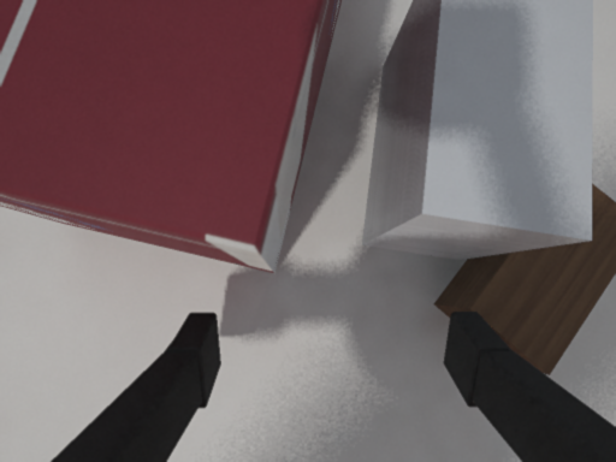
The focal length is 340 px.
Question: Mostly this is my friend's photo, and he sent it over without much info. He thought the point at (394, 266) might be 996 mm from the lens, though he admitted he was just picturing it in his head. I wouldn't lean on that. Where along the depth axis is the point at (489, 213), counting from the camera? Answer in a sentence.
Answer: I'd say 83 mm.

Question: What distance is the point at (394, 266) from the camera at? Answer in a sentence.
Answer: It's roughly 146 mm from the lens.

